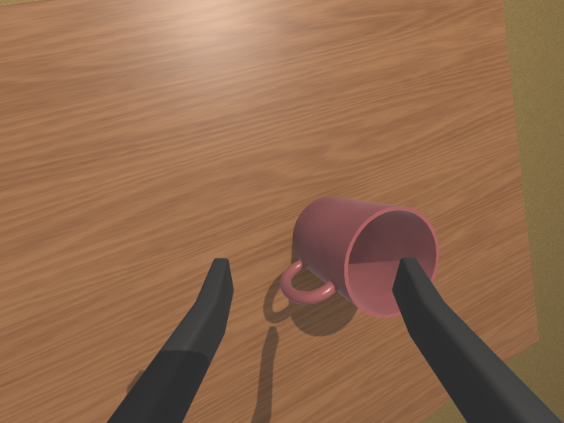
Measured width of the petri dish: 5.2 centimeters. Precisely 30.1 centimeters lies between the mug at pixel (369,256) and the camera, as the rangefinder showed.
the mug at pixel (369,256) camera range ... 30.1 centimeters.
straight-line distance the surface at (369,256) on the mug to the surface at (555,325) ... 260.1 centimeters.
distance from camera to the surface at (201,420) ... 28.9 centimeters.
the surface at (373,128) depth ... 31.2 centimeters.
